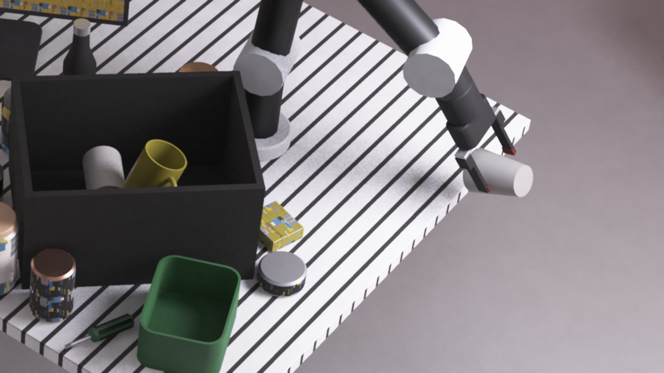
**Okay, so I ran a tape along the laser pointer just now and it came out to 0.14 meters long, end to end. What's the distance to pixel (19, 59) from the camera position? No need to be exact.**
I'd say 4.3 meters.

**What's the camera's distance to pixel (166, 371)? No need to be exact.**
Estimated at 3.8 meters.

